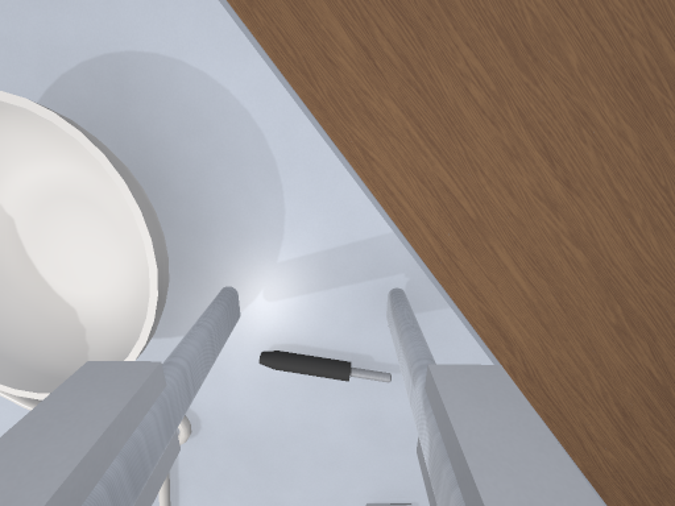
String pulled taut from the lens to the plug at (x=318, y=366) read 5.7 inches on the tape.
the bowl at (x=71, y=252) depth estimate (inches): 5.9
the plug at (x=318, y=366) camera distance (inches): 5.7
